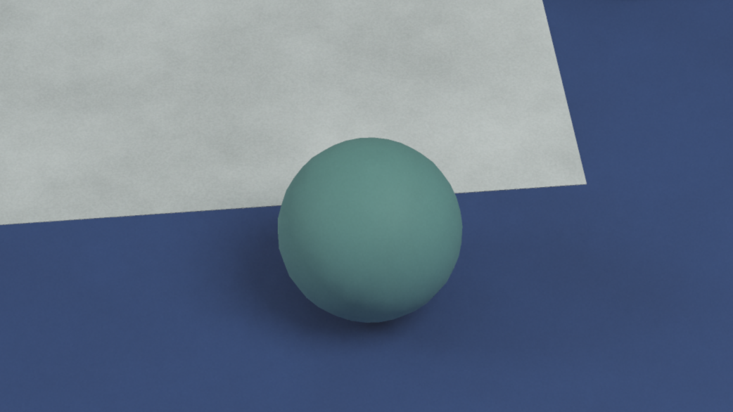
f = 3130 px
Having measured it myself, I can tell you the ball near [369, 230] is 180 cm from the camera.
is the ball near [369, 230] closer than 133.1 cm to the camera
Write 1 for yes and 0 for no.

0

